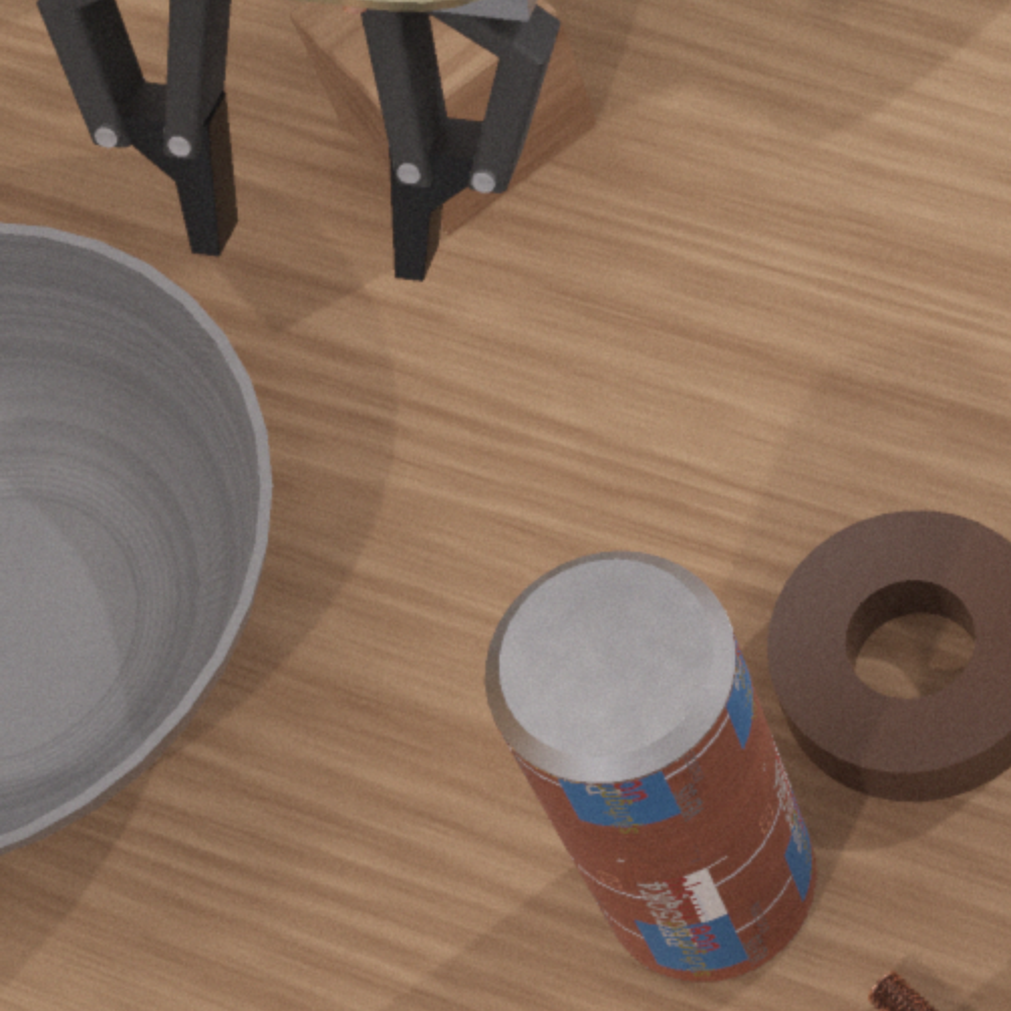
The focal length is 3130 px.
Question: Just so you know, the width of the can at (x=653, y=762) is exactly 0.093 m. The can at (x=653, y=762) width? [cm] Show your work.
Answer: True size ≈ 9.3 cm, as given
There's nothing to calculate: the width is 9.3 cm.
